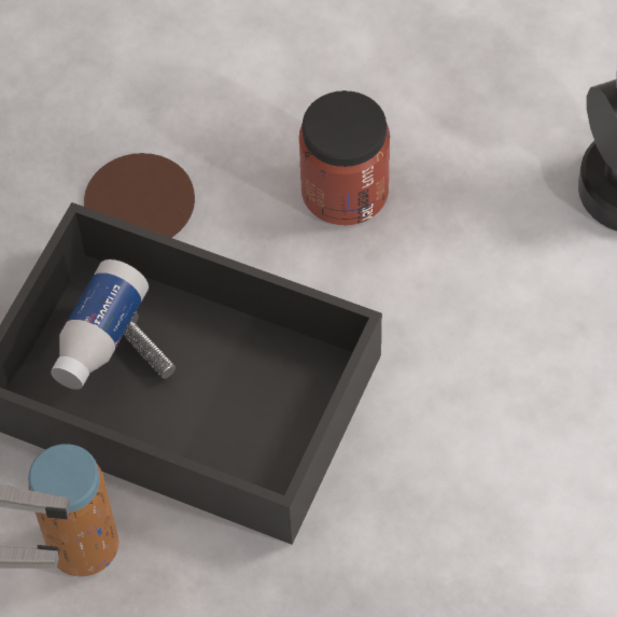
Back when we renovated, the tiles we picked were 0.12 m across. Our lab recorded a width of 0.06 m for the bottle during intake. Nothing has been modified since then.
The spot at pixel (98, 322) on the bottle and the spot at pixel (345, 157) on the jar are 0.33 m apart.
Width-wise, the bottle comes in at 0.06 m.
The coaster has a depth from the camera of 2.38 m.
